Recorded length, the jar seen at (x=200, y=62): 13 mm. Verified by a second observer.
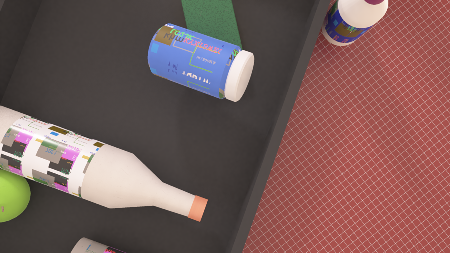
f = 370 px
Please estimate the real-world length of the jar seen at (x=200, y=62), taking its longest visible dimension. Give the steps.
13 mm can't be right, so I'll go by the picture.
Depth ≈ 44.9 cm
Edges: (149, 45), (249, 79)
Size in pixels = √((249 - 149)² + (79 - 45)²) = 106 px
True size = depth · size in pixels / focal length = 44.9 · 106 / 370 = 12.9 cm
